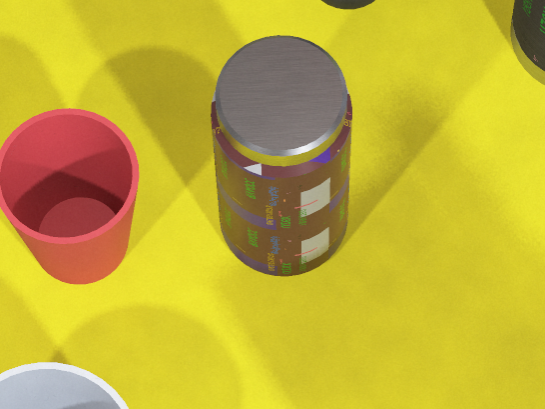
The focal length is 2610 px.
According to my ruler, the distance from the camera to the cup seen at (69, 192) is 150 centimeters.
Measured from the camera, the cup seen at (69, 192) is 150 centimeters away.
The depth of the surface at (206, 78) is 153.9 centimeters.
